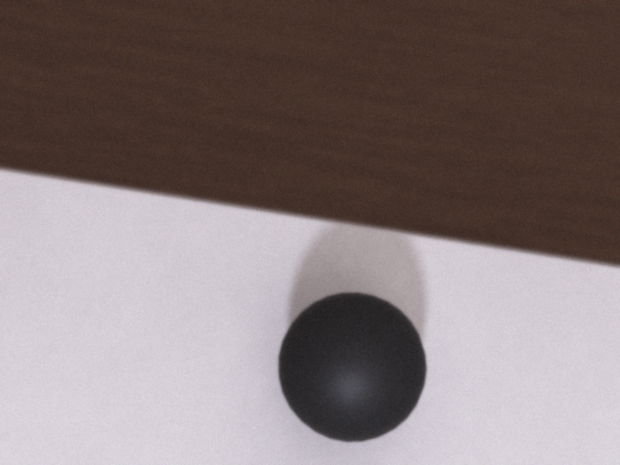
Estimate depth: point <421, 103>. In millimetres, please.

1171 mm

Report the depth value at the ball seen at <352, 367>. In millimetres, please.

224 mm

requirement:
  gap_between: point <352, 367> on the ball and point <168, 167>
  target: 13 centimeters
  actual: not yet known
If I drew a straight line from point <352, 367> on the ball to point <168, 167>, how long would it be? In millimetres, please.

920 mm

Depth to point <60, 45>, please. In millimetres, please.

1210 mm

